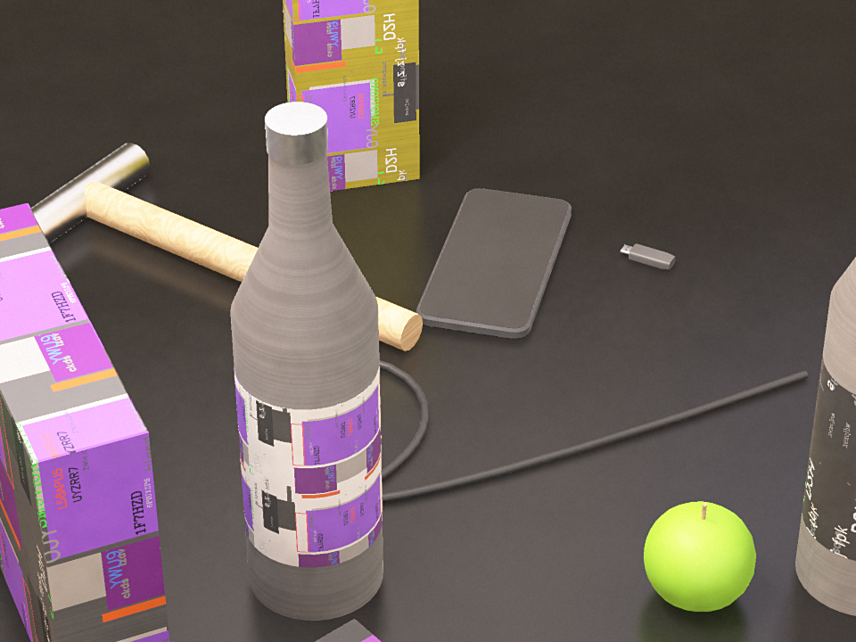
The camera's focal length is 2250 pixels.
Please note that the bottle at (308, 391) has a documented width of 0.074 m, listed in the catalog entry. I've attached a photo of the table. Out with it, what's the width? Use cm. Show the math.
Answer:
Actual size = 7.4 cm (your figure)
So the width is 7.4 cm.
